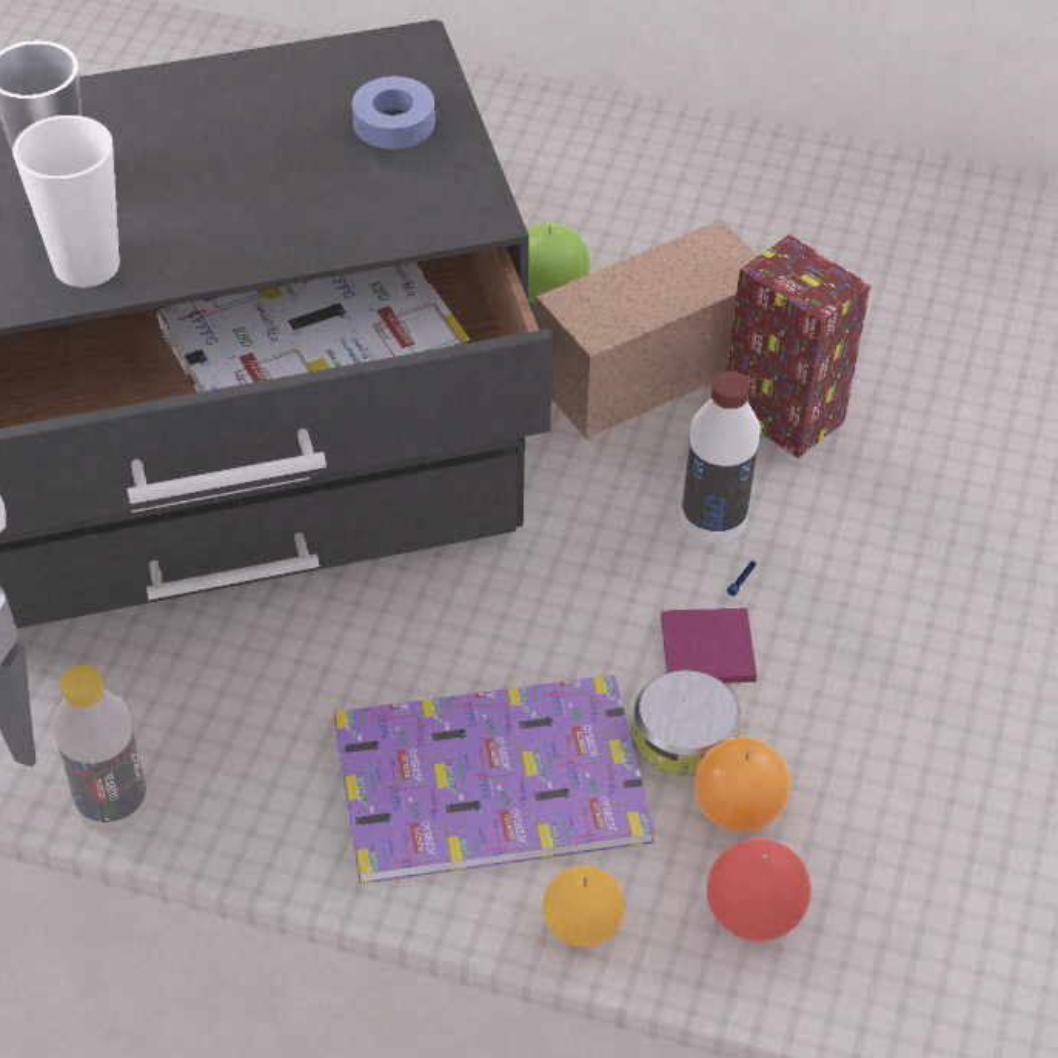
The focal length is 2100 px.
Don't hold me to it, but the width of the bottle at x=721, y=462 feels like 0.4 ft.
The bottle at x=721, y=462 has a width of 0.2 ft.
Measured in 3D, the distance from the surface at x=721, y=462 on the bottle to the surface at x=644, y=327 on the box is 0.6 ft.
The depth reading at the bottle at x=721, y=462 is 5.7 ft.
